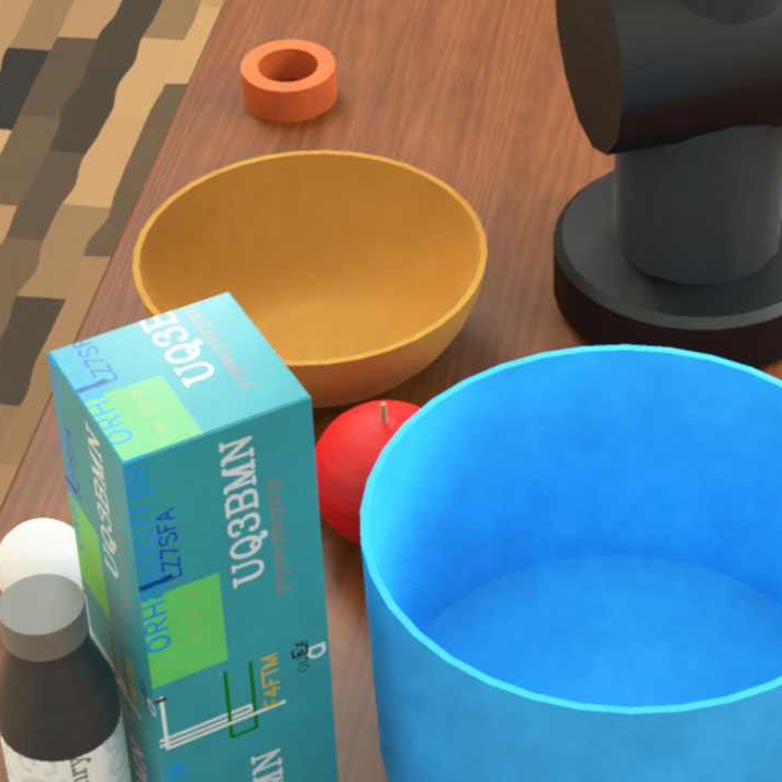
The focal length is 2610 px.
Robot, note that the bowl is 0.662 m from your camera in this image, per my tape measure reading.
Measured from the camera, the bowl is 0.662 m away.
